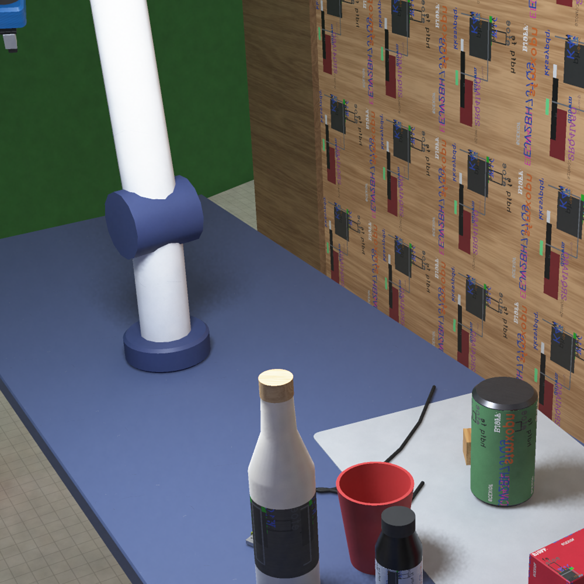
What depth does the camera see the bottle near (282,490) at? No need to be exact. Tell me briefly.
Roughly 40 inches.
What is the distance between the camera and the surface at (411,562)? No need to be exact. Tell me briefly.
Close to 40 inches.
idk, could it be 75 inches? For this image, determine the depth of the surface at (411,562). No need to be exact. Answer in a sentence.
The camera is 40 inches from the surface at (411,562).
